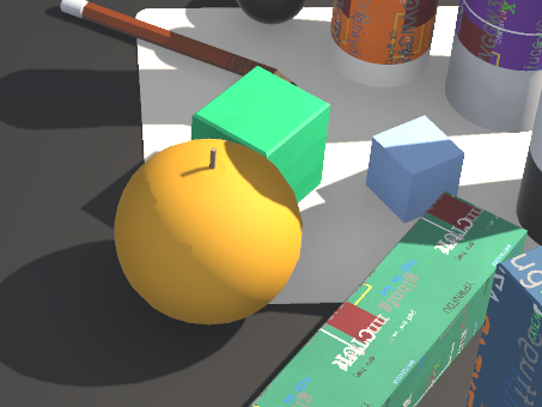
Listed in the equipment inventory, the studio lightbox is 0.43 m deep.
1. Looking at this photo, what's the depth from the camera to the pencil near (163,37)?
~0.916 m
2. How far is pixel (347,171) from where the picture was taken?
~0.862 m
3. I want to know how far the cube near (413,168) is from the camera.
~0.821 m
